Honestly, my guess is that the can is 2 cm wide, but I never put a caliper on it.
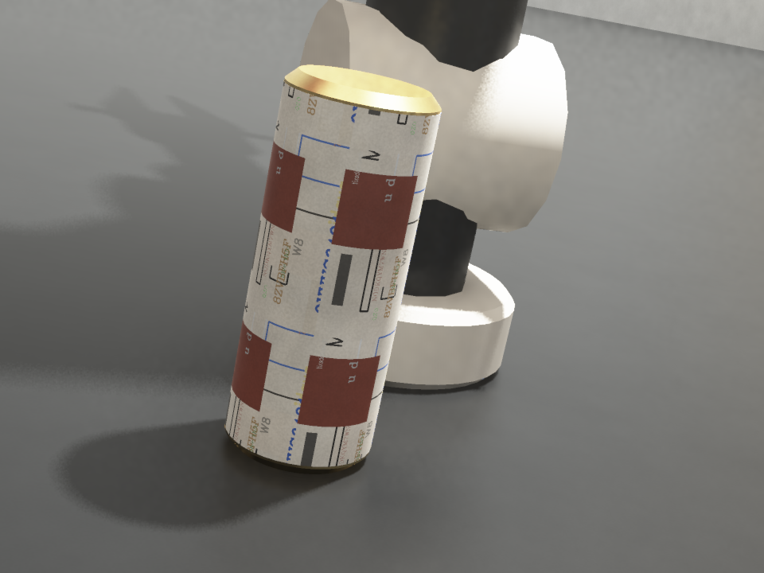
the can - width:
5 cm
